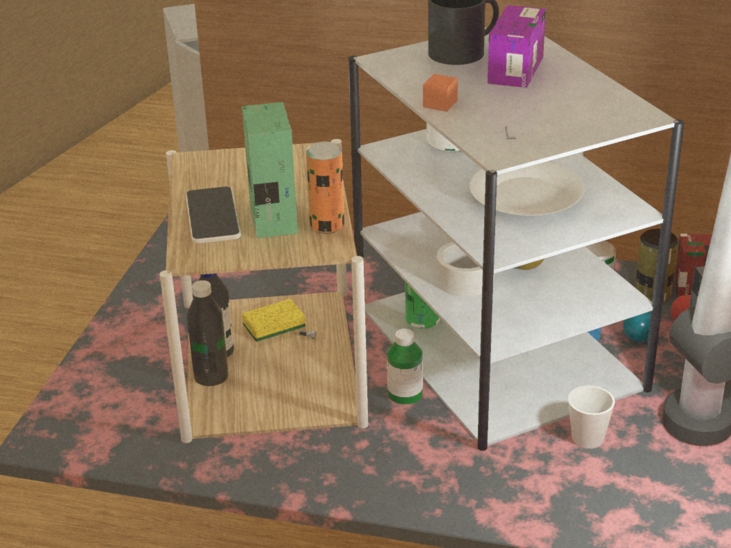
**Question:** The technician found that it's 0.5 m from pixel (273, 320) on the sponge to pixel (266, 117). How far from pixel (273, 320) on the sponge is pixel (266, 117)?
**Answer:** 0.5 m

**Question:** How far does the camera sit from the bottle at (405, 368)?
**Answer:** 2.21 m

